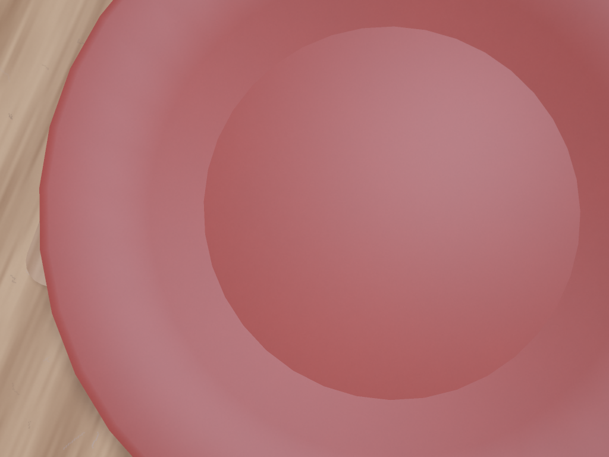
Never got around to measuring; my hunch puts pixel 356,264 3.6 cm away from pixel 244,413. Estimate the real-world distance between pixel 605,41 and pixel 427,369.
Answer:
13.3 cm
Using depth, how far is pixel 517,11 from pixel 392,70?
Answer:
5 cm
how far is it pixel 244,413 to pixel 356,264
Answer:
6.4 cm
